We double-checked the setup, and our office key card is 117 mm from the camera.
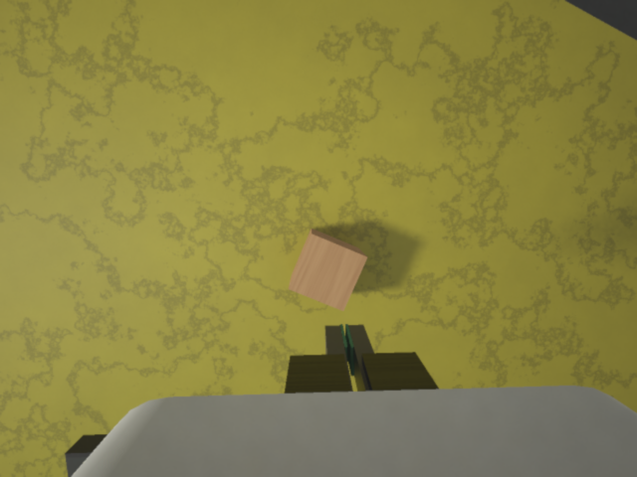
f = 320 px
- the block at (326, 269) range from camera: 220 mm.
